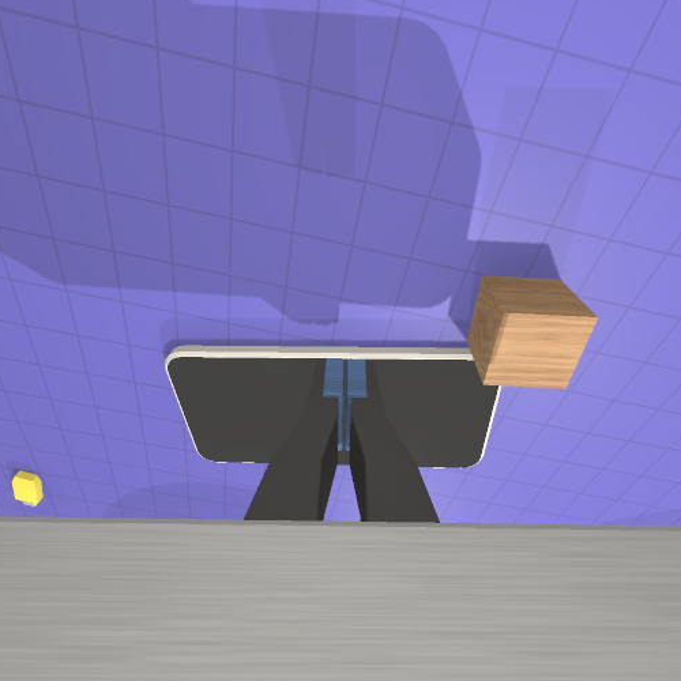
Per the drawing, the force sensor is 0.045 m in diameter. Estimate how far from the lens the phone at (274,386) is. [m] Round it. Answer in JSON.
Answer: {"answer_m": 0.18}
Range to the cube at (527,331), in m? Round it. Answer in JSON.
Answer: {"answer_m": 0.13}
